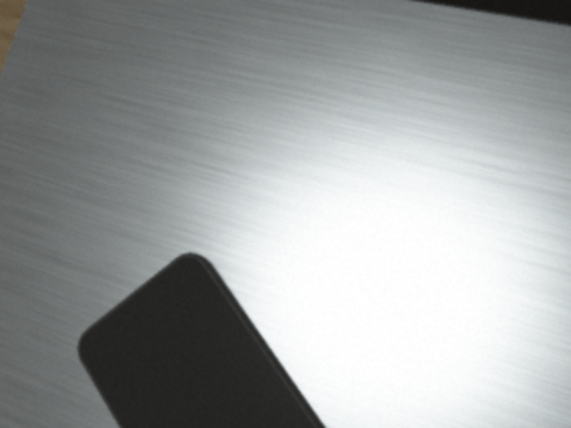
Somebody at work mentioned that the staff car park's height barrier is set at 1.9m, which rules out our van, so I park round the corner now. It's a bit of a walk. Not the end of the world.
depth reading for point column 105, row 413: 0.27m
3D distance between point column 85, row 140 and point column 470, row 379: 0.189m
